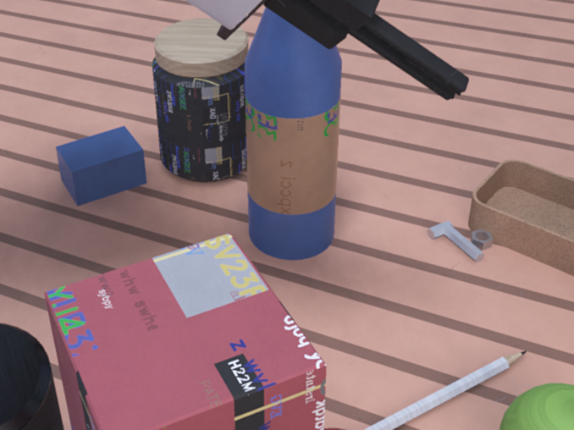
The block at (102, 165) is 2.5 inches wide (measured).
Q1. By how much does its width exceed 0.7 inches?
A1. It works out to 1.8 inches.

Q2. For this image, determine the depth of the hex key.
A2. 22.9 inches.

